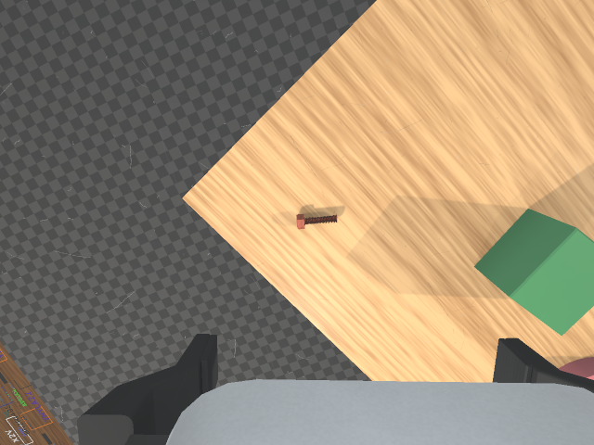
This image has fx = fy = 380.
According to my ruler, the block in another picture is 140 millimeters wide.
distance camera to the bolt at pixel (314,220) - 351 millimeters
